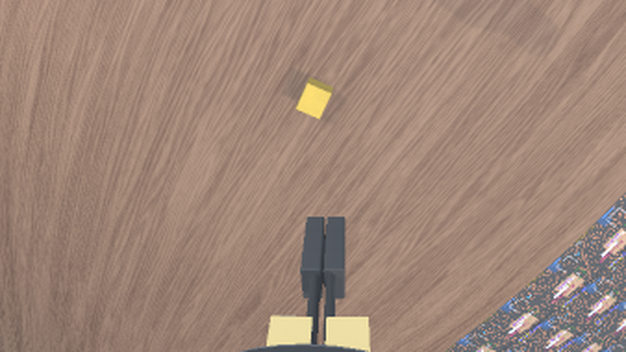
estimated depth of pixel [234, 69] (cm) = 41.2
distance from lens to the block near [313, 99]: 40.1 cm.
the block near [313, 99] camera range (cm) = 40.1
